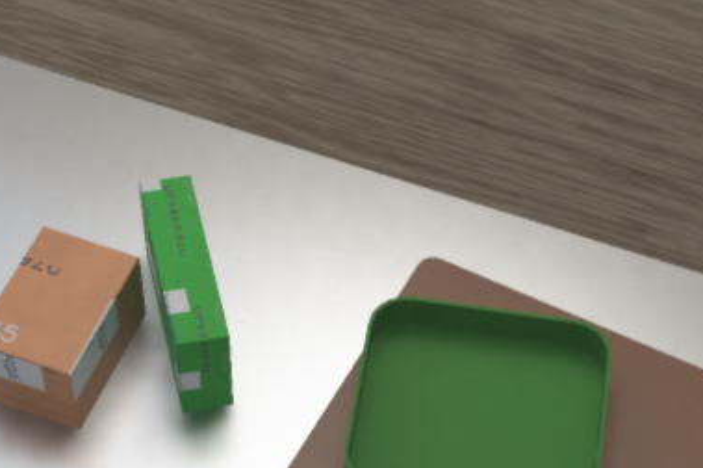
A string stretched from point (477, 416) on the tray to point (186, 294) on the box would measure 0.23 m.
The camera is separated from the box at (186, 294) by 1.37 m.
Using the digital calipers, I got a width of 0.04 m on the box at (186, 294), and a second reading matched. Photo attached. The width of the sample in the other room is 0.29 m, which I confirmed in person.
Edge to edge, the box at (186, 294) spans 0.04 m.
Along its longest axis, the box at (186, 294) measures 0.16 m.
